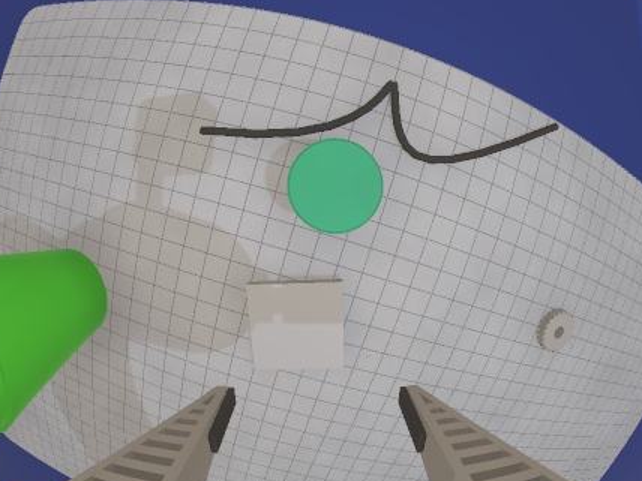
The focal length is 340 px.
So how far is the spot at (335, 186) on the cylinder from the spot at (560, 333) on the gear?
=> 198 mm
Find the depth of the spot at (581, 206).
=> 192 mm
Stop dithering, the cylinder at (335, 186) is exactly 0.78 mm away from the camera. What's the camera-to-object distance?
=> That 0.78 mm doesn't fit this picture. I'd estimate 144 mm.
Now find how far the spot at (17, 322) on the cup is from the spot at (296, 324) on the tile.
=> 151 mm
